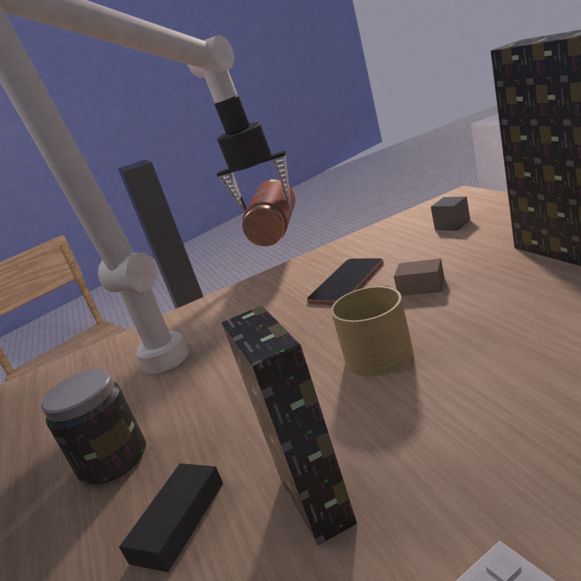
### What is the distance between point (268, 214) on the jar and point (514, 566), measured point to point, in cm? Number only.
70

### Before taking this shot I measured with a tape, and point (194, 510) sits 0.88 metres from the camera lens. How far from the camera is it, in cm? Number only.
88

